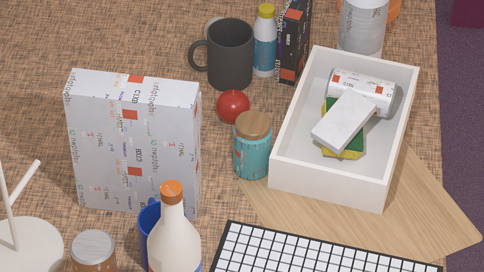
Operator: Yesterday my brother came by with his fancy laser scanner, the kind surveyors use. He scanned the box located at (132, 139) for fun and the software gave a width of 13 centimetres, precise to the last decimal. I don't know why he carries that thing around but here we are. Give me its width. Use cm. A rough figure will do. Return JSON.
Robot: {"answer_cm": 13}
